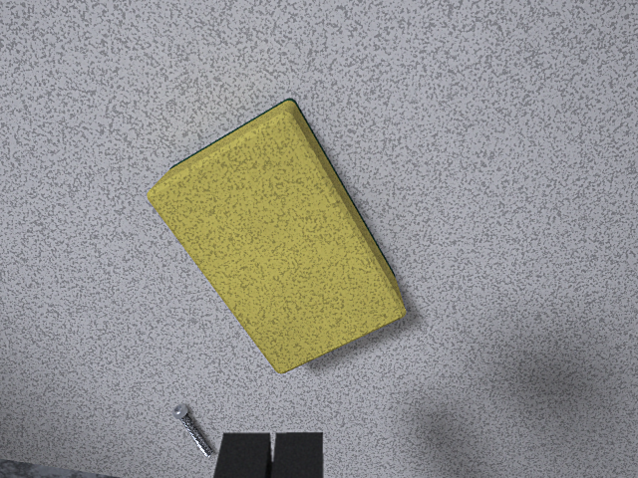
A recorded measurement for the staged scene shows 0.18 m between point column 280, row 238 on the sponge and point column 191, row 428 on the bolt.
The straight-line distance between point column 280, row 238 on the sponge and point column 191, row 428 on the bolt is 0.18 m.
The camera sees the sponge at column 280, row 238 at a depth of 0.25 m.
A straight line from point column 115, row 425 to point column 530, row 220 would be 0.31 m long.
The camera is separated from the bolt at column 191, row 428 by 0.35 m.
